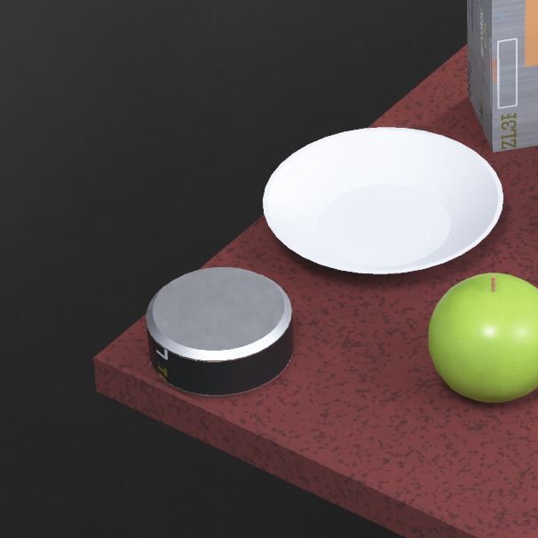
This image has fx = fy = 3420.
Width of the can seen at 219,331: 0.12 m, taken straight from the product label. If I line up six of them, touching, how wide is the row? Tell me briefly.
That comes to 0.72 m.
